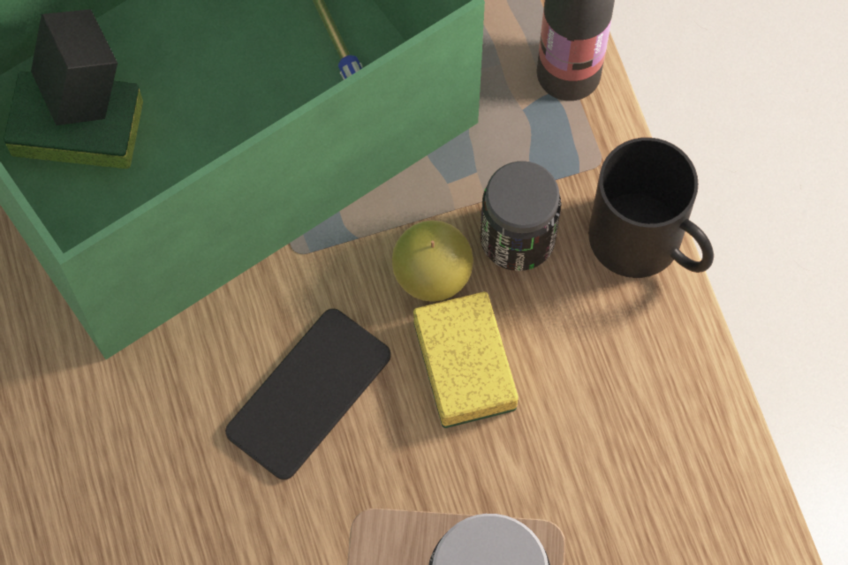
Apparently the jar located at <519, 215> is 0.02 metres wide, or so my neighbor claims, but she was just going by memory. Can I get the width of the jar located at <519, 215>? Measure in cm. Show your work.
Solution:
Depth: about 161.8 cm
Endpoints: (482, 213), (558, 218)
Size in the image = sqrt((558 - 482)^2 + (218 - 213)^2) = 76 px
Focal length: about 1900 px
Physical size = depth * size in the image / focal length = 161.8 * 76 / 1900 = 6.5 cm
